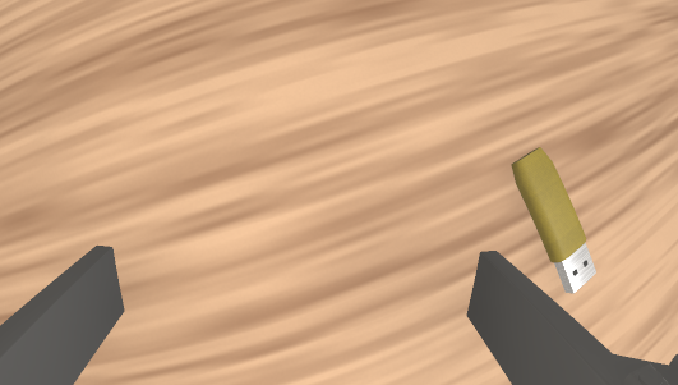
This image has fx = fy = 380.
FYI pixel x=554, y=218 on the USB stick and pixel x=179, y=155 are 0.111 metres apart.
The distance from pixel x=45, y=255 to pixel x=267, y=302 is 0.069 metres.
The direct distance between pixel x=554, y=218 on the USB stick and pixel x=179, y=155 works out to 0.111 metres.
